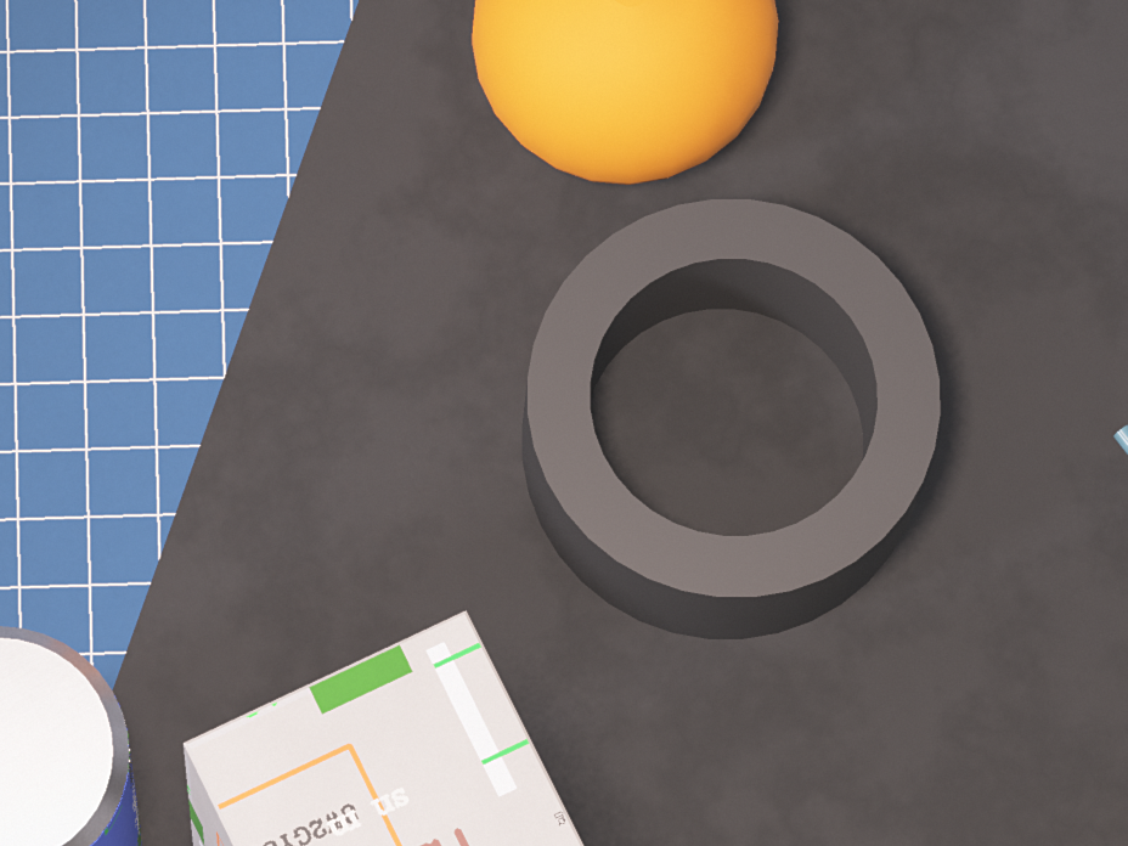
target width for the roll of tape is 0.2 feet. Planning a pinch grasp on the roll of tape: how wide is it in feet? The width of the roll of tape is 0.4 feet.
